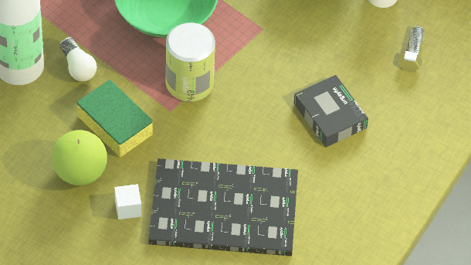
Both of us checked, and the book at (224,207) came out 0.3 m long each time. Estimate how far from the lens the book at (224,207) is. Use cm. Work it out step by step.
Real size ≈ 30.0 cm, as given
Edge pixels: (153, 201), (294, 212)
Size in pixels = √((294 - 153)² + (212 - 201)²) = 141 px
Focal length ≈ 2370 px
Depth = focal length · real size / size in pixels = 2370 · 30.0 / 141 = 504.3 cm
